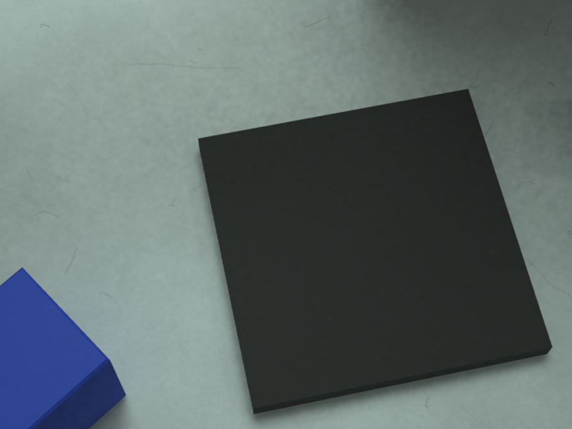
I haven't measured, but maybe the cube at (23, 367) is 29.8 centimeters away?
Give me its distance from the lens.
32.4 centimeters
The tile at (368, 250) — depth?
37.7 centimeters
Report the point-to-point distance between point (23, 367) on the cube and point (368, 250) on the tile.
12.2 centimeters
